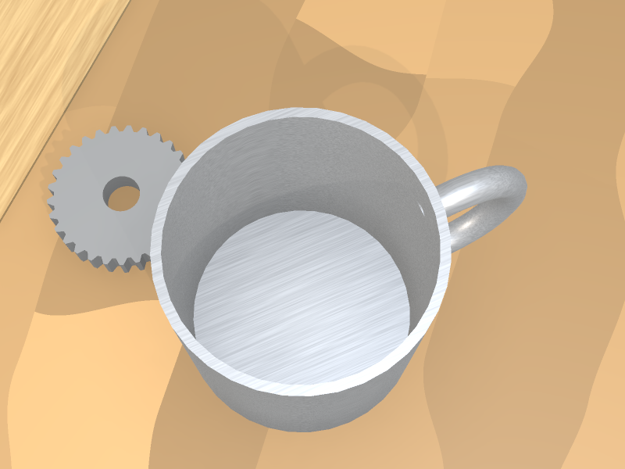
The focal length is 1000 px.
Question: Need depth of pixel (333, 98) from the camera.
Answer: 38.7 centimetres

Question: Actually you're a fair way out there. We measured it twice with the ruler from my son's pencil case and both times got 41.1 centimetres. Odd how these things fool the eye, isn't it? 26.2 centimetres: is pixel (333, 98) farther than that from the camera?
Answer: yep

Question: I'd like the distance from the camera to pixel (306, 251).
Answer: 38.7 centimetres

